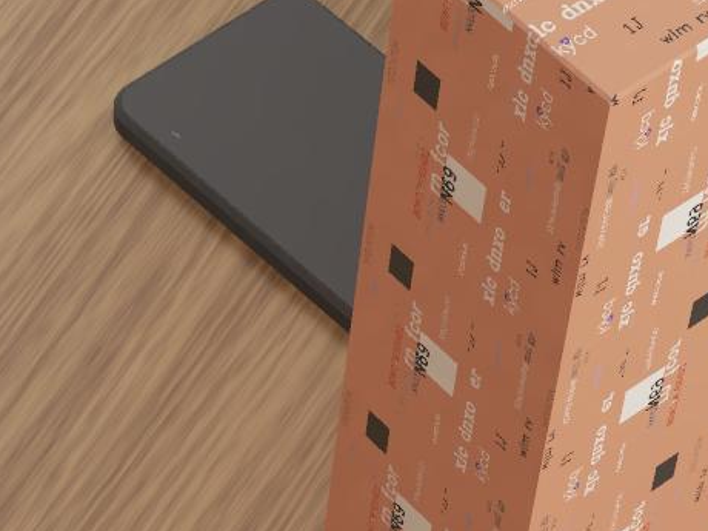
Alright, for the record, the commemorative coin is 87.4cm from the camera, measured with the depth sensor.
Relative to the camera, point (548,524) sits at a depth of 91.2cm.
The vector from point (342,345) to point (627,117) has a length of 24.5cm.
